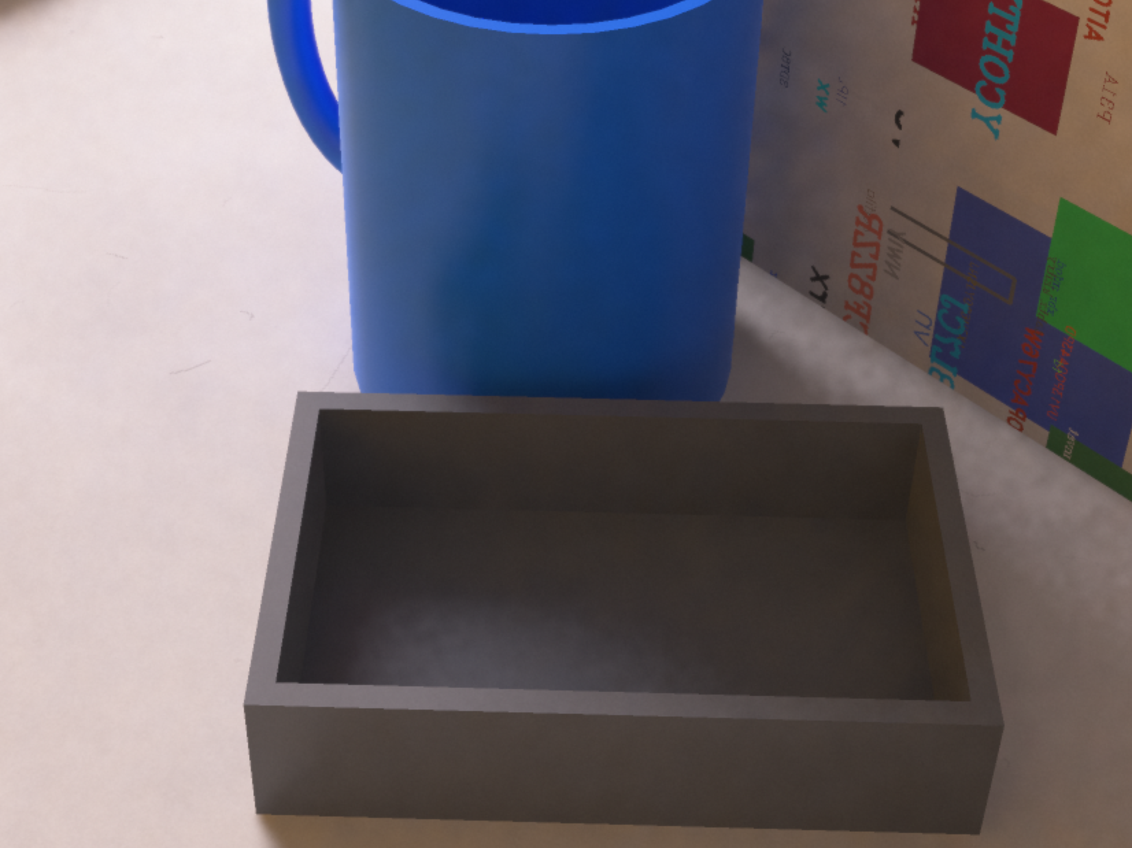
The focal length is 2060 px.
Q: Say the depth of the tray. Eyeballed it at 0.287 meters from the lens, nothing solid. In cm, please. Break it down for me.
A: True size ≈ 8.1 cm
Edges: (621, 823), (633, 400)
Size in pixels = sqrt((633 - 621)^2 + (823 - 400)^2) = 423 px
Depth = focal length * true size / size in pixels = 2060 * 8.1 / 423 = 39.4 cm
